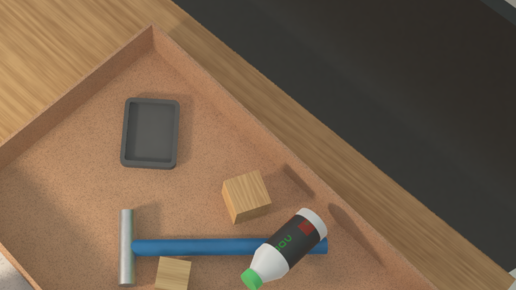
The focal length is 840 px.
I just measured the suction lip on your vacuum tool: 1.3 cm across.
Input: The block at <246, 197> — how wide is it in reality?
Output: The block at <246, 197> has a width of 6.1 cm.
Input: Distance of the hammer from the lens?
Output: The distance from the camera to the hammer is 121.6 cm.
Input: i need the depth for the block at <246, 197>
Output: The block at <246, 197> is at a depth of 121.6 cm.
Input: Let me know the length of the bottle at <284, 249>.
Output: The overall length of the bottle at <284, 249> works out to 14.1 cm.
